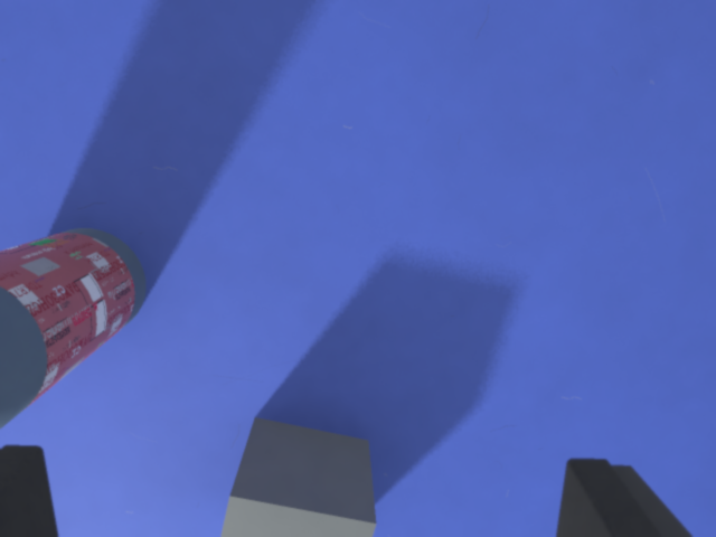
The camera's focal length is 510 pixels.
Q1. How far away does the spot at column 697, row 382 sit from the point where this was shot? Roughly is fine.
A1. It's 28 cm away.

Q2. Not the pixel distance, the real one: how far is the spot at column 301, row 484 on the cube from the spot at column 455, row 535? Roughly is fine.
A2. Approximately 12 cm.

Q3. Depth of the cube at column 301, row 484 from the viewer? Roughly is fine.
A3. Approximately 23 cm.

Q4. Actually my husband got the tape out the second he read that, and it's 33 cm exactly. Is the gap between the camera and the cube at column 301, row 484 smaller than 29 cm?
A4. No.

